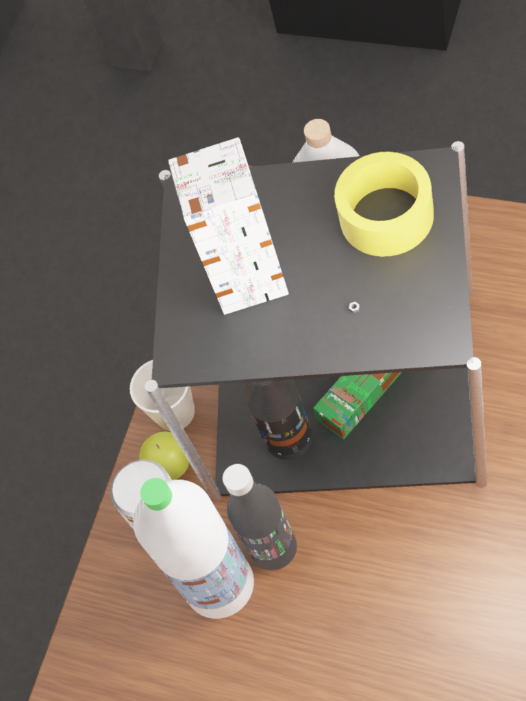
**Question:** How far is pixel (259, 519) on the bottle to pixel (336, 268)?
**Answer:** roughly 29.7 cm

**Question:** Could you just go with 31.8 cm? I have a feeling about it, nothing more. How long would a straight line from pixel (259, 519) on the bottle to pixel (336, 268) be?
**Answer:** roughly 29.7 cm

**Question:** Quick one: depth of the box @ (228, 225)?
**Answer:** roughly 117.9 cm

